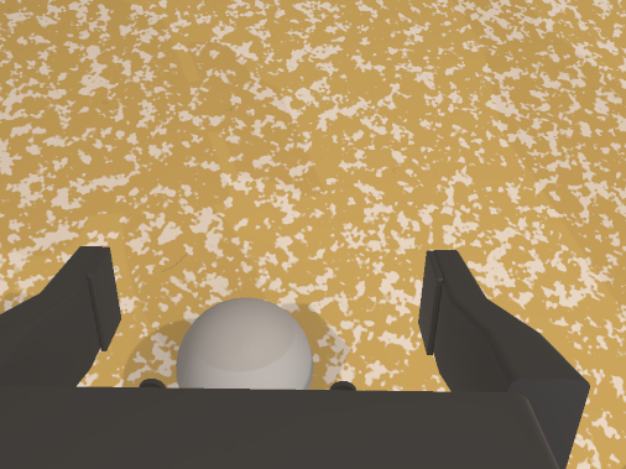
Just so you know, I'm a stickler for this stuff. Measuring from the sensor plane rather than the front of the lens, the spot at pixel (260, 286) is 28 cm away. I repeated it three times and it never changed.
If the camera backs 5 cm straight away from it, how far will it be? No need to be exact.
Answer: 33 cm.
